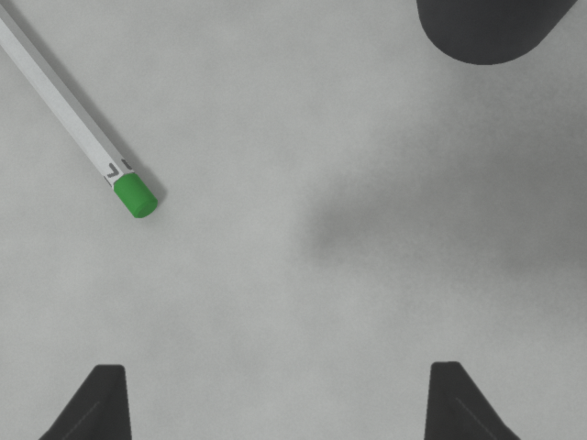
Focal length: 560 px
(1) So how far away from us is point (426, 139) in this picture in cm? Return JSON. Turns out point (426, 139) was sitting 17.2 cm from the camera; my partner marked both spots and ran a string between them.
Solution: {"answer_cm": 17.2}
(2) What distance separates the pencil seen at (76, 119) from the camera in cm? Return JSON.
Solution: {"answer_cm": 18.6}
